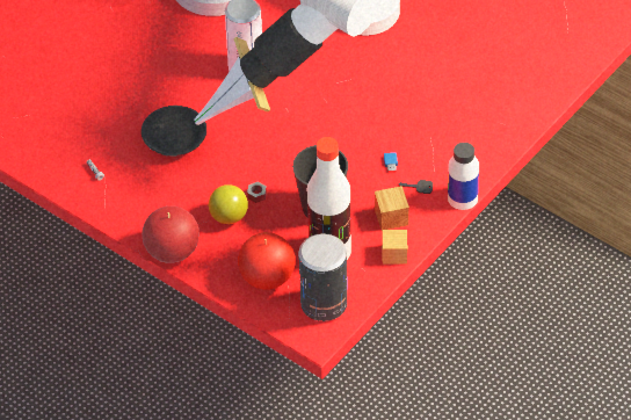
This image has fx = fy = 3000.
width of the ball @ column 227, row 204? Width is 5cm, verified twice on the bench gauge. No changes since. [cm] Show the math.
Real size = 5.0 cm (given)
No estimate is needed, so the answer is 5.0 cm.
